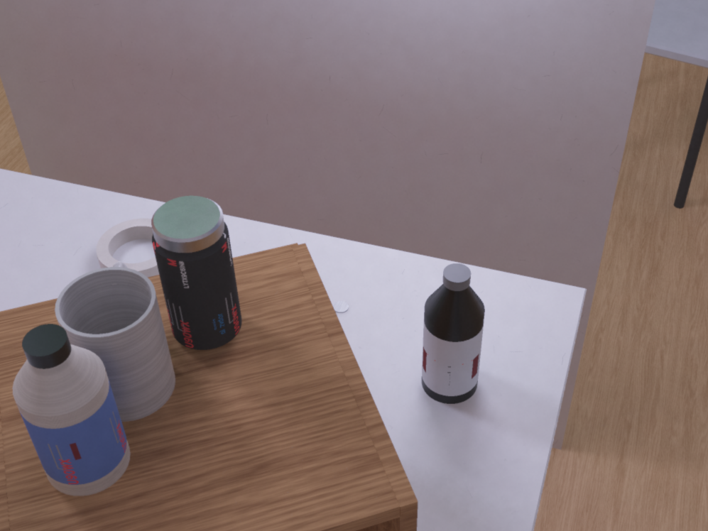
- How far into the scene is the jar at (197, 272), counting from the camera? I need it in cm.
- In camera coordinates, the jar at (197, 272) has a depth of 77.2 cm.
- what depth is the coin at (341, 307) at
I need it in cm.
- The range from the camera to the coin at (341, 307) is 125.7 cm.
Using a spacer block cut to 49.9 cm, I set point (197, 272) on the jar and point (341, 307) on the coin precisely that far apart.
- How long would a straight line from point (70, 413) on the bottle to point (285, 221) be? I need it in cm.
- As the crow flies, point (70, 413) on the bottle to point (285, 221) is 117.8 cm.
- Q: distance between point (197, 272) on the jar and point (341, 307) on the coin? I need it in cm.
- Straight-line distance, point (197, 272) on the jar to point (341, 307) on the coin: 49.9 cm.
